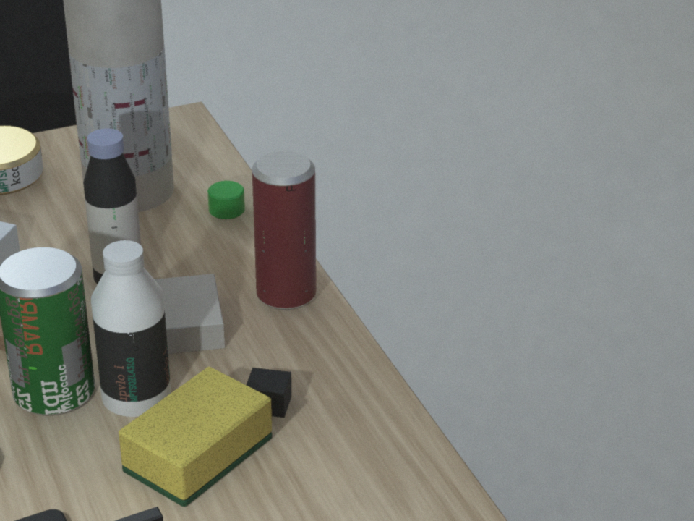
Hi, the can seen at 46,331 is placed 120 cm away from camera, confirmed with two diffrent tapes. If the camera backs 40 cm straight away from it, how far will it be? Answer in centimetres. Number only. 160
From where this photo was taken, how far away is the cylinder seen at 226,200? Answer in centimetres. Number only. 149.6
